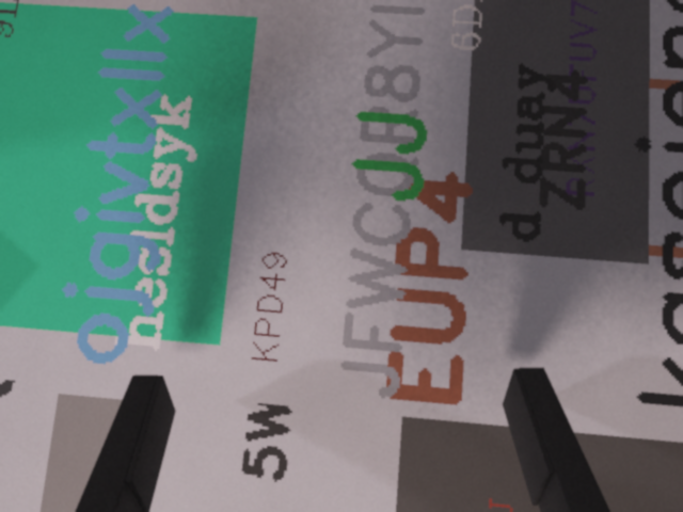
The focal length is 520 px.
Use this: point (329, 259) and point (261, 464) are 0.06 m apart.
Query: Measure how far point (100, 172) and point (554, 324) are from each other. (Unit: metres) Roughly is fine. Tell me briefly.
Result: In the real scene, point (100, 172) and point (554, 324) are separated by 0.14 m, point to point.
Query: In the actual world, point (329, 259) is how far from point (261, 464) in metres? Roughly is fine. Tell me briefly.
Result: The segment joining point (329, 259) and point (261, 464) has a length of 0.06 m.
